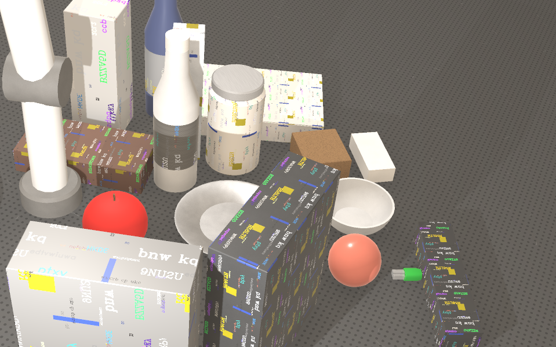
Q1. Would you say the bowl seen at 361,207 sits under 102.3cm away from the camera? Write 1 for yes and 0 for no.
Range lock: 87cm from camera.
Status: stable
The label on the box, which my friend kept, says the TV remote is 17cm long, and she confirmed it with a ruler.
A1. 1

